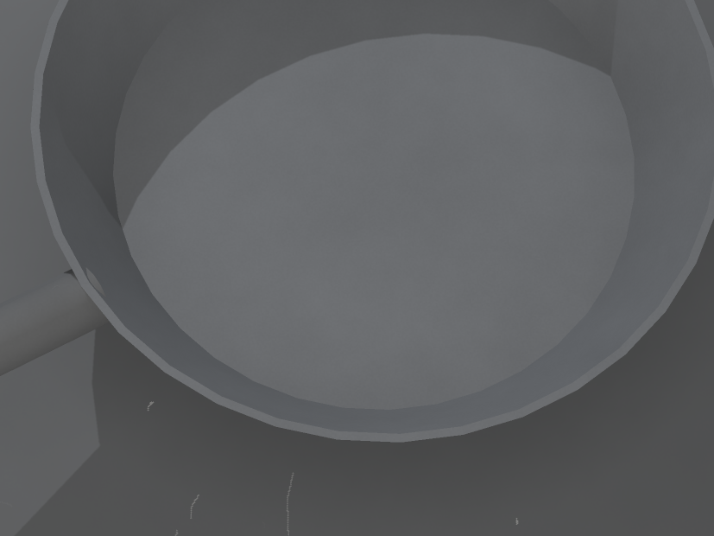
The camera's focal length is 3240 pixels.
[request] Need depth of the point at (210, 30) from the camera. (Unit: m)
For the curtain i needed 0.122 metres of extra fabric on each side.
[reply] 1.173 metres.
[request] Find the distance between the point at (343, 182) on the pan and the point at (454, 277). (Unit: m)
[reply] 0.053 metres.
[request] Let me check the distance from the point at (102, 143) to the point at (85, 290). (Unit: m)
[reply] 0.078 metres.
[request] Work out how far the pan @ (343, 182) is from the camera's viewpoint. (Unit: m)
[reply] 1.151 metres.
